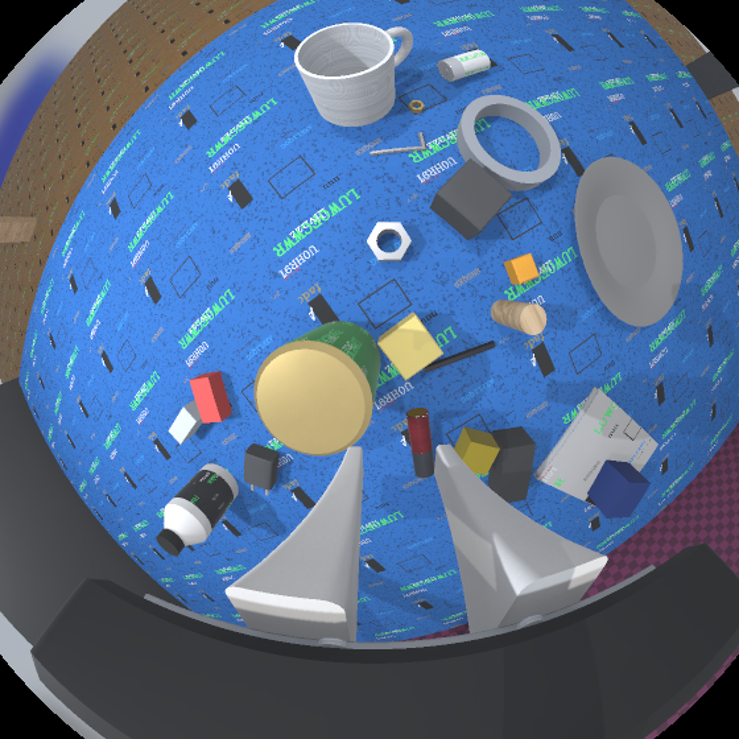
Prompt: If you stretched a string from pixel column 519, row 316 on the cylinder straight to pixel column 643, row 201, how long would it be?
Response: 255 mm

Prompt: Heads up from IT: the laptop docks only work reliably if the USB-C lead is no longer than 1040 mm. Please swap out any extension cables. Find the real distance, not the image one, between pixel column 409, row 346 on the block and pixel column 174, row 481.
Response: 387 mm

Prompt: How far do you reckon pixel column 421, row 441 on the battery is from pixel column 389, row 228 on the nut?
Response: 190 mm

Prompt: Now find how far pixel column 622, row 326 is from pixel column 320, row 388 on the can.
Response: 320 mm

